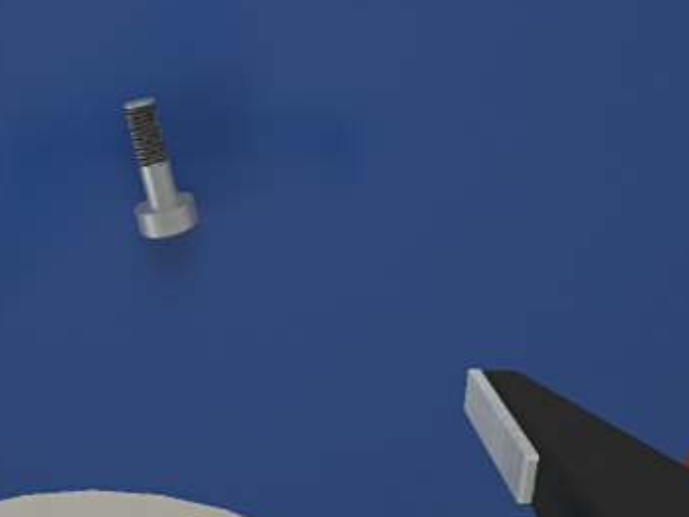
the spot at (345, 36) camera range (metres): 0.161
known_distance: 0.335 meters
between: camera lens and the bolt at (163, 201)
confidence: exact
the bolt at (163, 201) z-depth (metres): 0.335
